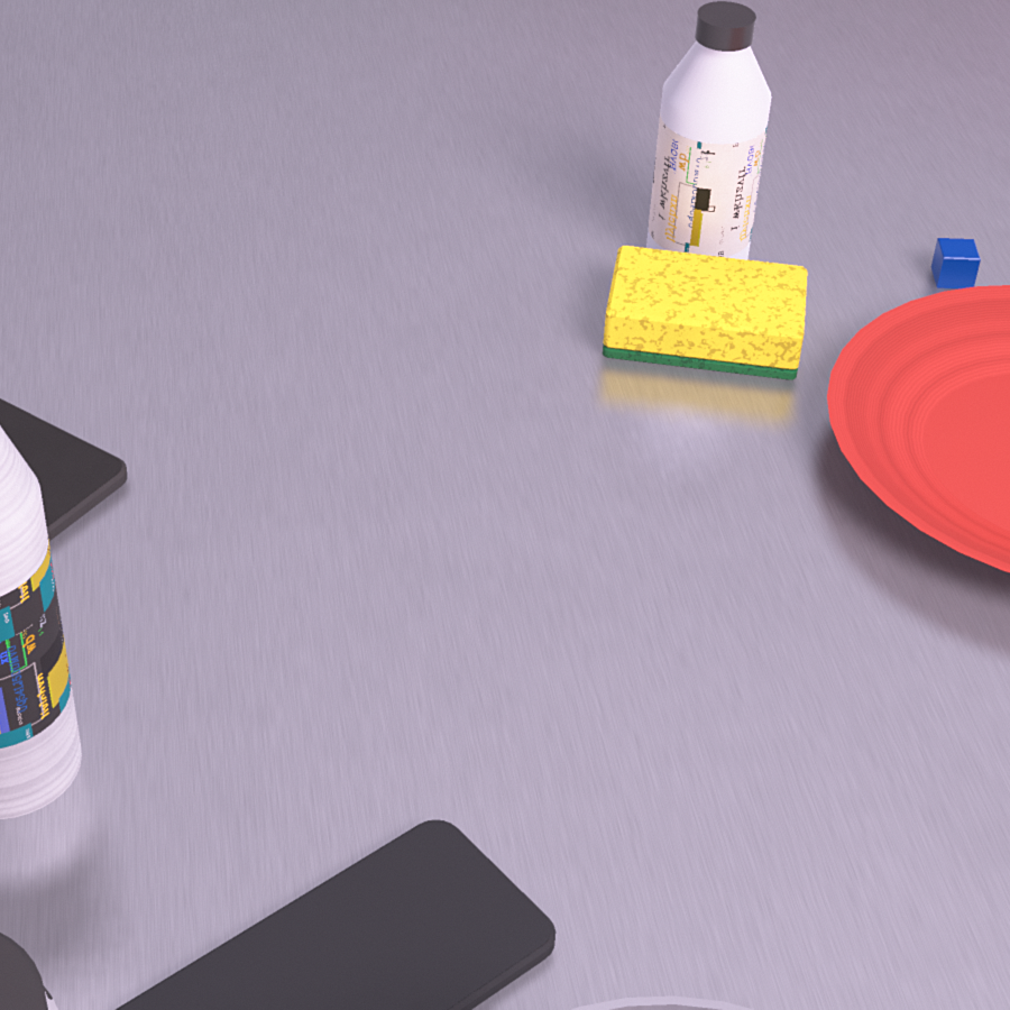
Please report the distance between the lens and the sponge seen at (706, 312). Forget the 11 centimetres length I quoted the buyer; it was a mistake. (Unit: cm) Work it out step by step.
True size ~ 10.0 cm
Opposite edges: (608, 300), (803, 324)
Size in the image = sqrt((803 - 608)**2 + (324 - 300)**2) = 196 px
Focal length ~ 1900 px
Depth = focal length * true size / size in the image = 1900 * 10.0 / 196 = 96.9 cm
